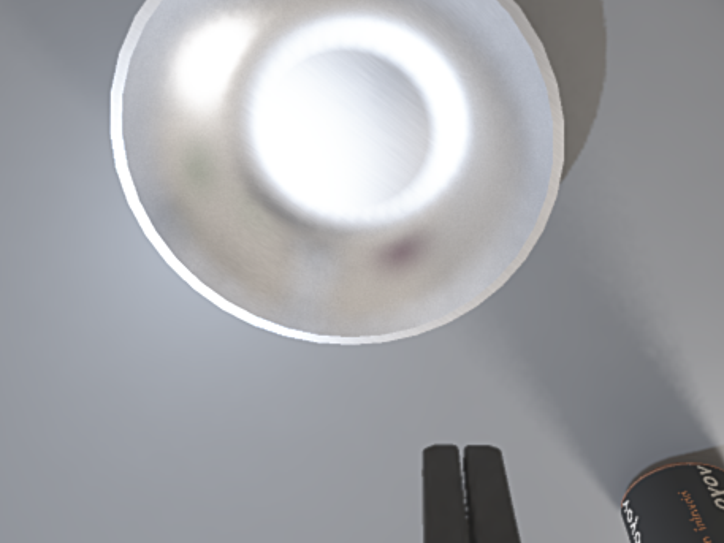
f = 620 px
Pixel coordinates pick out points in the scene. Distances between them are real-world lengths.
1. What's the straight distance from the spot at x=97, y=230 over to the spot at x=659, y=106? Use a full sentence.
Between the spot at x=97, y=230 and the spot at x=659, y=106, the distance is 20.2 cm.
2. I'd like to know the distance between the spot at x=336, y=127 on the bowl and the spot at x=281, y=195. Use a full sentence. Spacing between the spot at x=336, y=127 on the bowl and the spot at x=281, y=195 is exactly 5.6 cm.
A straight line from the spot at x=336, y=127 on the bowl to the spot at x=281, y=195 would be 5.6 cm long.
